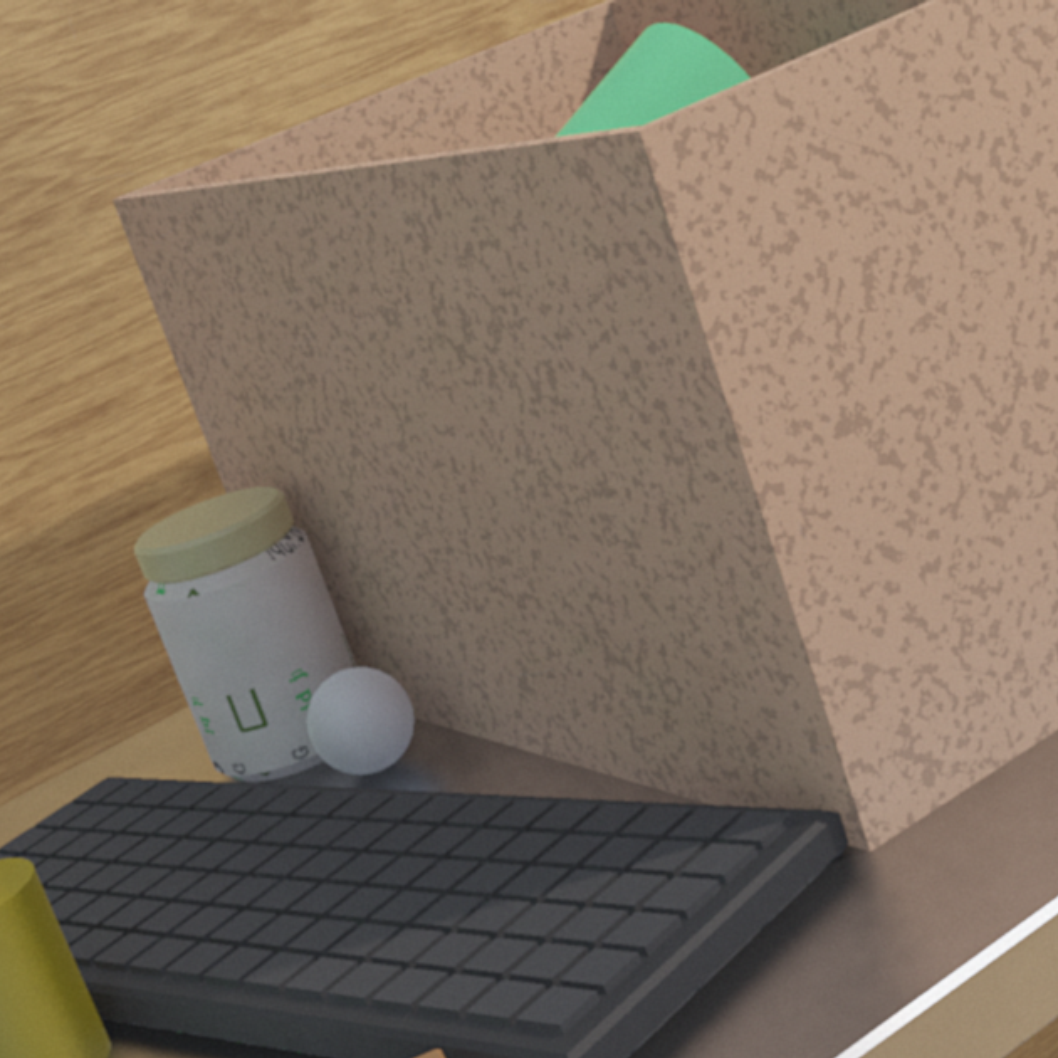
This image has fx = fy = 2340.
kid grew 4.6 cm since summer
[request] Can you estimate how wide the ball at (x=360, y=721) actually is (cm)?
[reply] 3.8
